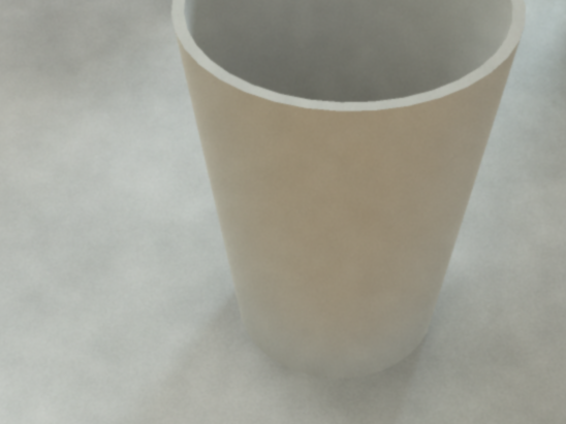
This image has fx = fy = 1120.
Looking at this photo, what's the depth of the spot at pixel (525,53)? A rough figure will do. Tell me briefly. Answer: 17 inches from the camera.
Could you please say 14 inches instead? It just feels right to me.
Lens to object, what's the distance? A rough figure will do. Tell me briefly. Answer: 17 inches or so.
